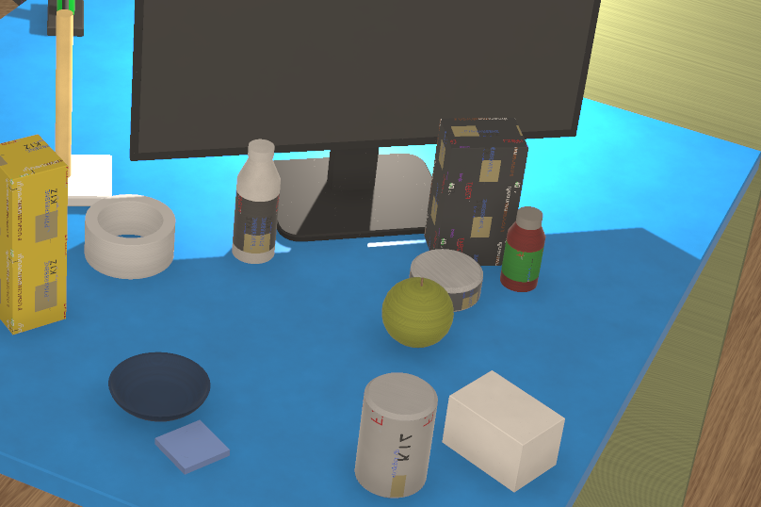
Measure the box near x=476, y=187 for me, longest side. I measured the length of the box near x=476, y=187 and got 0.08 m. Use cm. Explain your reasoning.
Real span = 8.0 cm (your figure)
Answer: 8.0 cm
